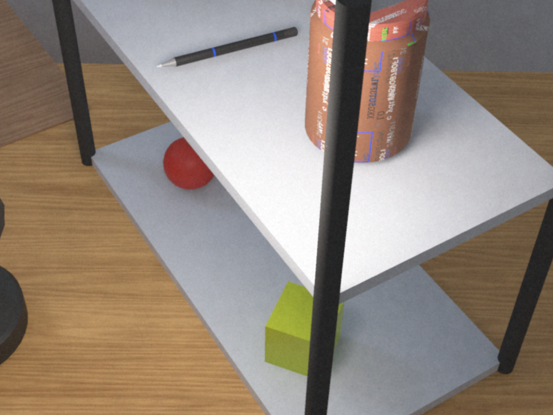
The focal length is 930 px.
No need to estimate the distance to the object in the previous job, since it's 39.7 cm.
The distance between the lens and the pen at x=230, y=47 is 84.8 cm.
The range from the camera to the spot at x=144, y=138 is 114.3 cm.
